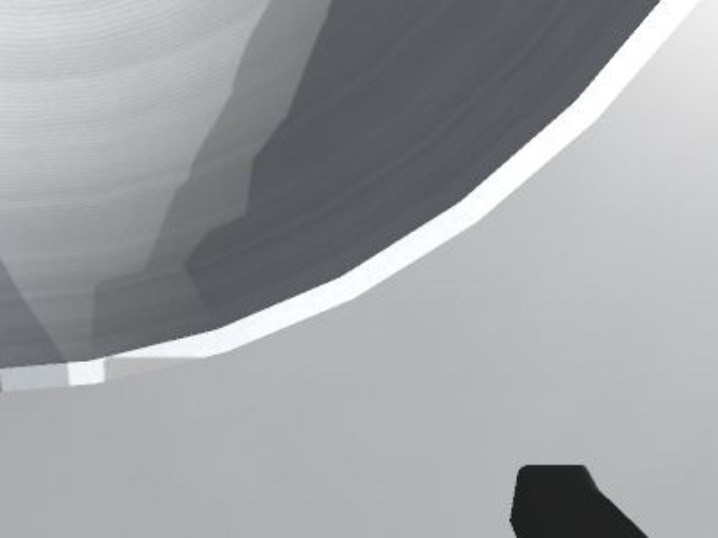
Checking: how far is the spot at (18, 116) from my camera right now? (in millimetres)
130

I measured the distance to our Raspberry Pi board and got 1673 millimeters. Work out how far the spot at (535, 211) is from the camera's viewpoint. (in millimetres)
171

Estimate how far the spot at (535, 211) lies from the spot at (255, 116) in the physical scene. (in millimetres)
65

